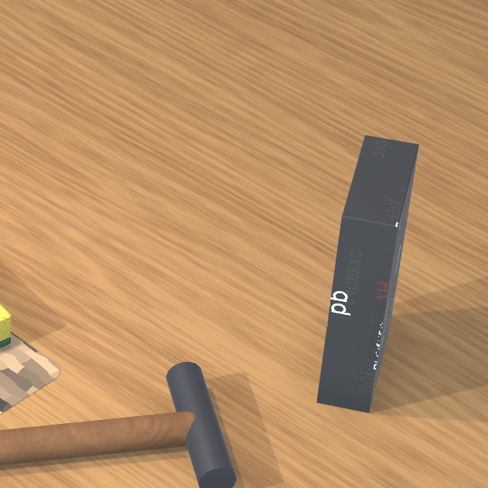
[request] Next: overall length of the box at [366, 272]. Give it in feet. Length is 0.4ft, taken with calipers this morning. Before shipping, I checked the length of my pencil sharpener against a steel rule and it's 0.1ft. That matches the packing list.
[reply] 0.4
